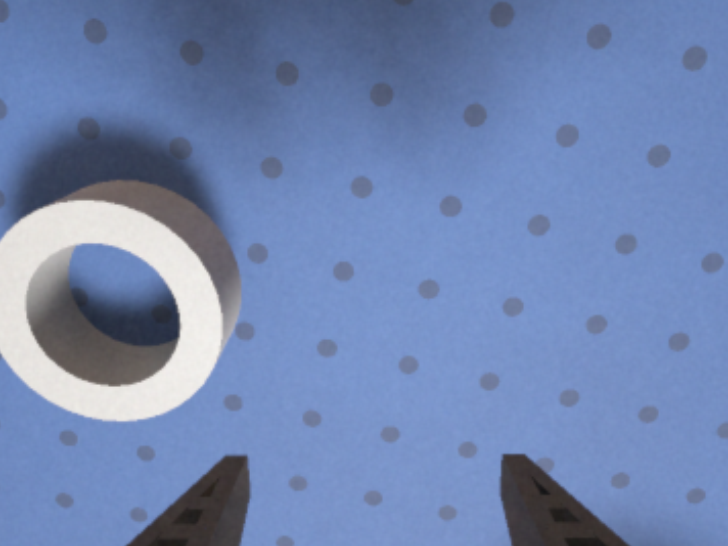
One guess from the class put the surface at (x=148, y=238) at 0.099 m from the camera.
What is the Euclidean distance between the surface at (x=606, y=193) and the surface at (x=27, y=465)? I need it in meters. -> 0.158 m
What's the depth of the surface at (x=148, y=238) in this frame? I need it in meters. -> 0.125 m
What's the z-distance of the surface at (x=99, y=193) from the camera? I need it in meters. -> 0.129 m
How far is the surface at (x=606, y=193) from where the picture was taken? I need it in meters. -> 0.139 m
